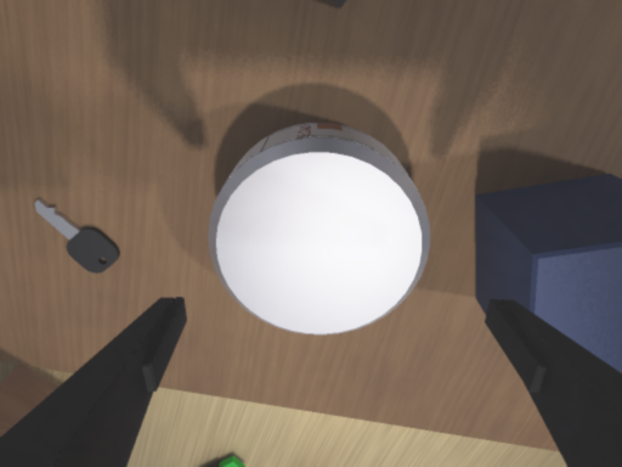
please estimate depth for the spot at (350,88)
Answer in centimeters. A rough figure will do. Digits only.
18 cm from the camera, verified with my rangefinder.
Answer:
18
